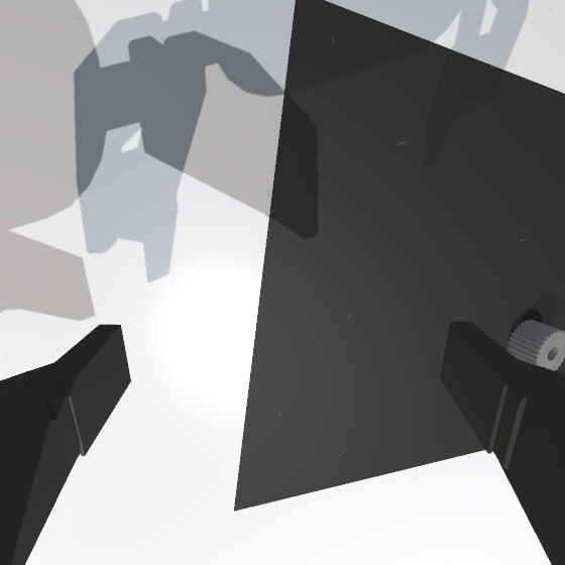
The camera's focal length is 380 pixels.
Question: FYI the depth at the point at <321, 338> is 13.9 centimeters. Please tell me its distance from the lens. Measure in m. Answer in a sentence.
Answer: The point at <321, 338> has a depth from the camera of 0.139 m.

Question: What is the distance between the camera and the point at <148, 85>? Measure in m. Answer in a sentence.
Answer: Measured from the camera, the point at <148, 85> is 0.096 m away.

